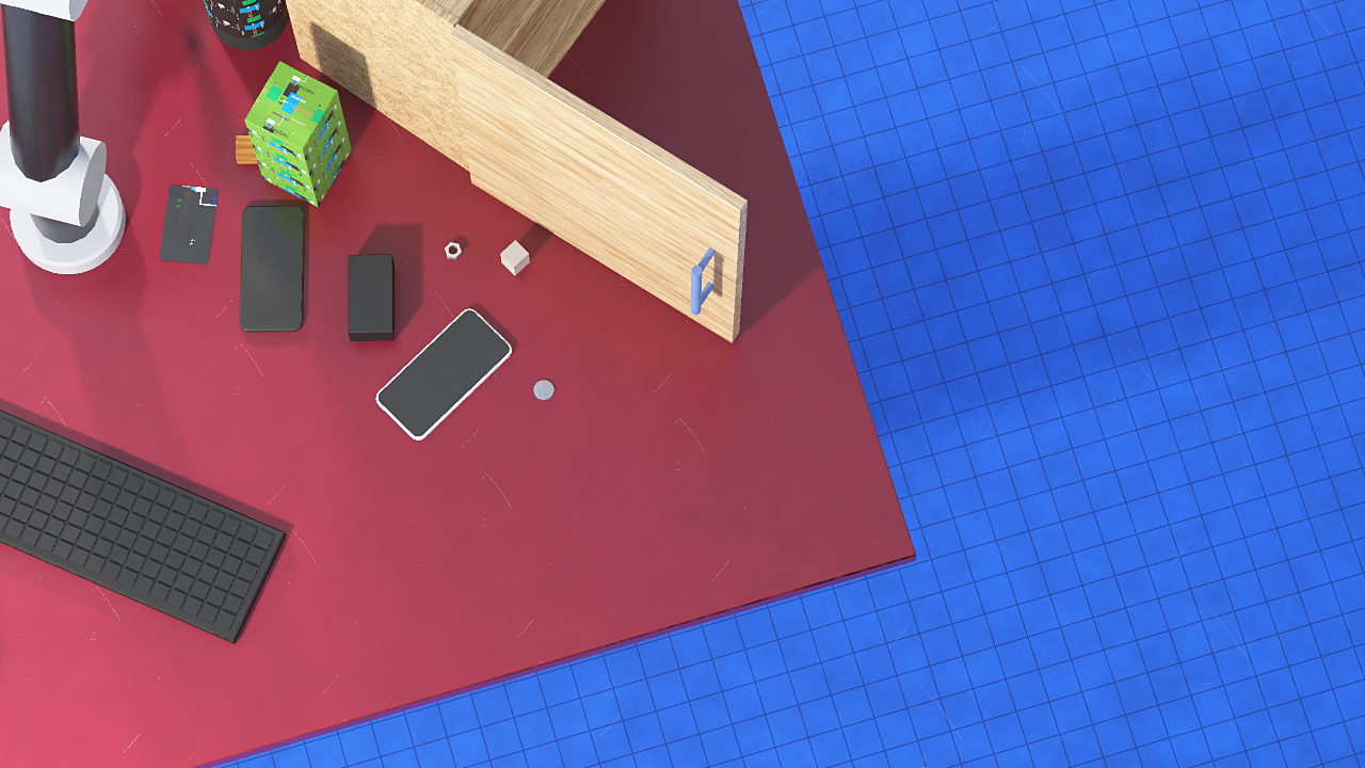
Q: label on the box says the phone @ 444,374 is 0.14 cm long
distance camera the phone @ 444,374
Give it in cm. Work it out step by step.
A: 0.14 cm can't be right, so I'll go by the picture.
Actual size ~ 14.4 cm
Endpoints: (395, 420), (491, 328)
Size in the image = sqrt((491 - 395)**2 + (420 - 328)**2) = 133 px
Focal length ~ 4030 px
Depth = focal length * actual size / size in the image = 4030 * 14.4 / 133 = 436.3 cm
